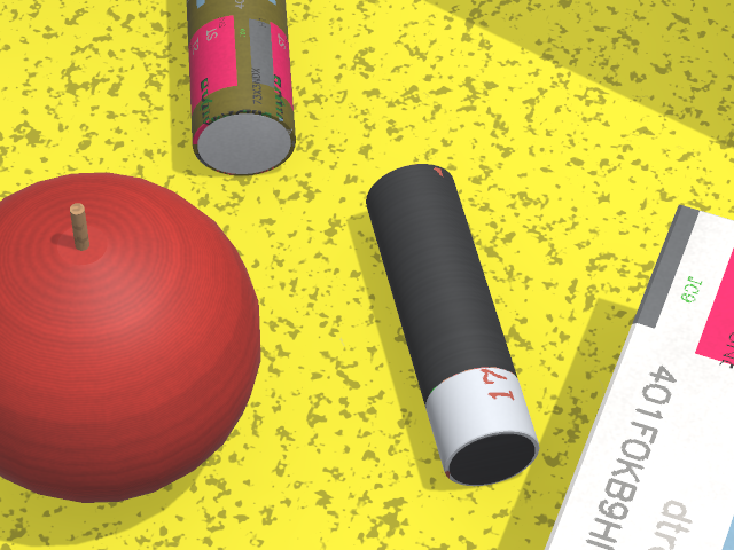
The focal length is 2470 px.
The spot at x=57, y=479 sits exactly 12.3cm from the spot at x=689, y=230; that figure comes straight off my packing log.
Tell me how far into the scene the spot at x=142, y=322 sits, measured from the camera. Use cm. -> approx. 42.2cm
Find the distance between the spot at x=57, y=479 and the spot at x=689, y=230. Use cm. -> 12.3cm
